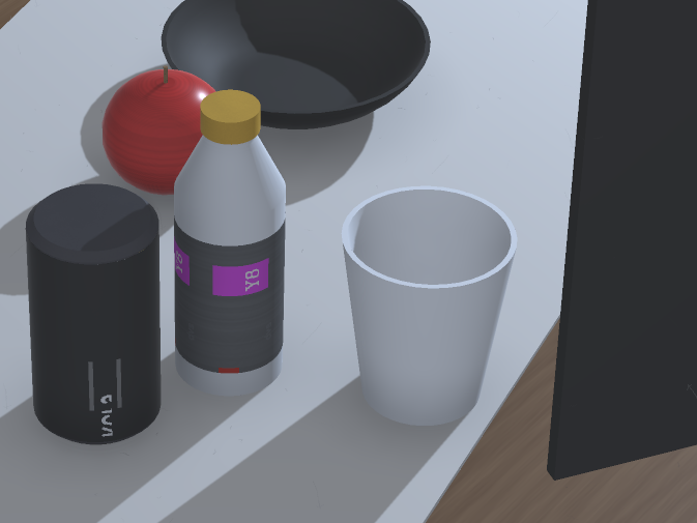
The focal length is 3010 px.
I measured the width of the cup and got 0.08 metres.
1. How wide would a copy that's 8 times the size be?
0.64 metres
